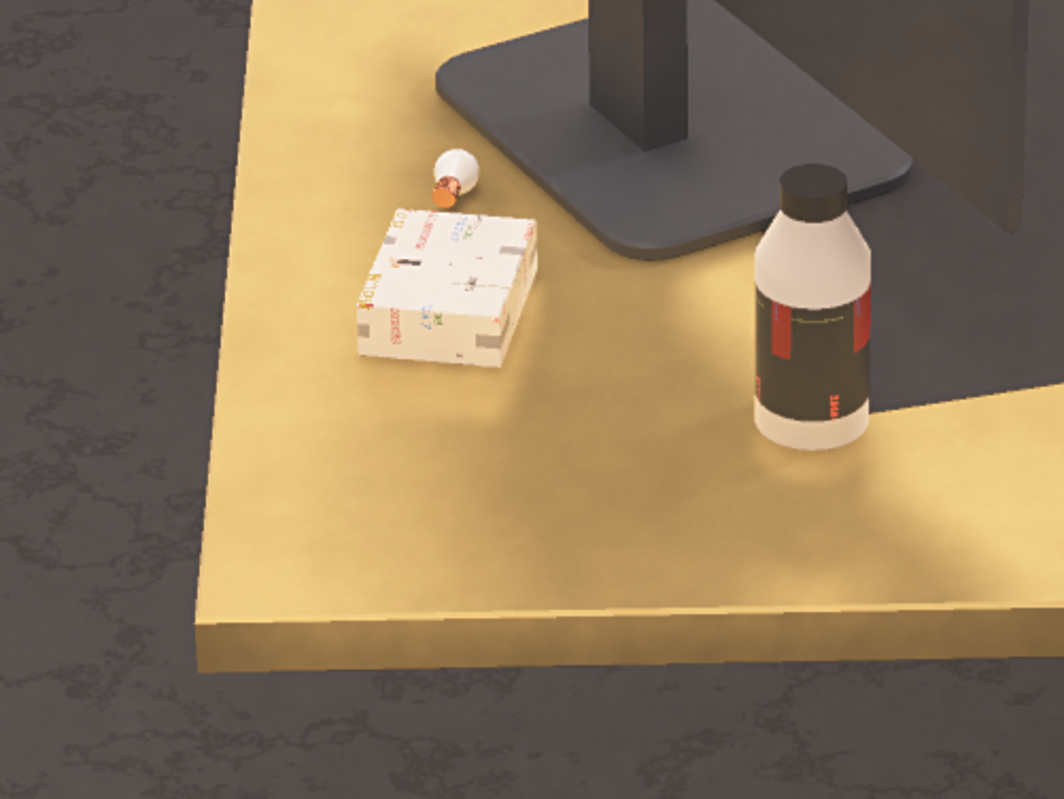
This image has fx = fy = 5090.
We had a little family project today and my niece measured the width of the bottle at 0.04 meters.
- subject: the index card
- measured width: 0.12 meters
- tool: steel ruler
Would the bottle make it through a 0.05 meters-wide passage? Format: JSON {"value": true}
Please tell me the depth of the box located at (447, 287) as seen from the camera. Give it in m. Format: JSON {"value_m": 1.86}
